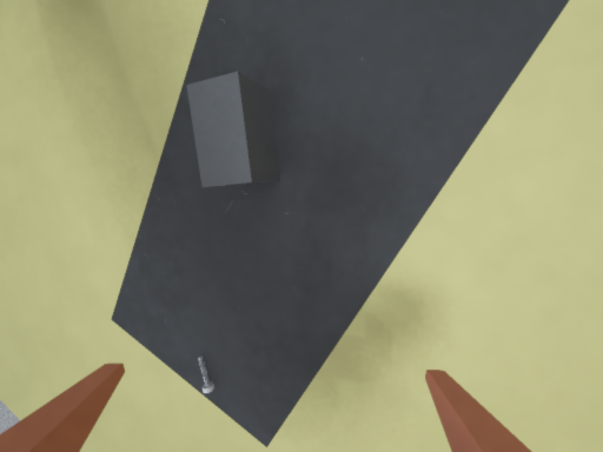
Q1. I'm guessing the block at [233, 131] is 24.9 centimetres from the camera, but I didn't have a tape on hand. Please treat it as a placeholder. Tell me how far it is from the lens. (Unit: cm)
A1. 18.4 centimetres

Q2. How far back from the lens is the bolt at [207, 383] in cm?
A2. 28.9 centimetres

